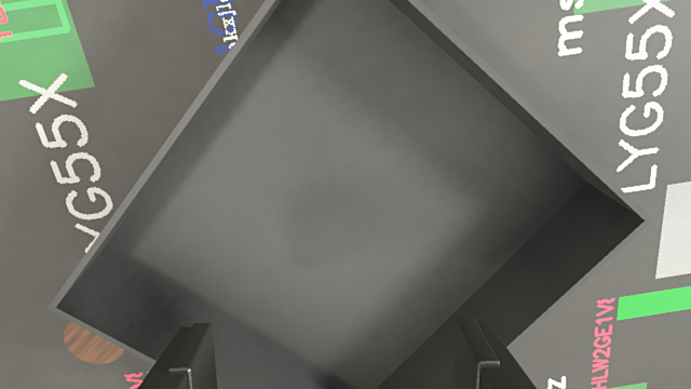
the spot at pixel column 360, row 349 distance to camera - 261 mm
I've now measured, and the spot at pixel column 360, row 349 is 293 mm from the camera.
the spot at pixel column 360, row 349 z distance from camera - 293 mm
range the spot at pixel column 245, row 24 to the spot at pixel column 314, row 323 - 167 mm
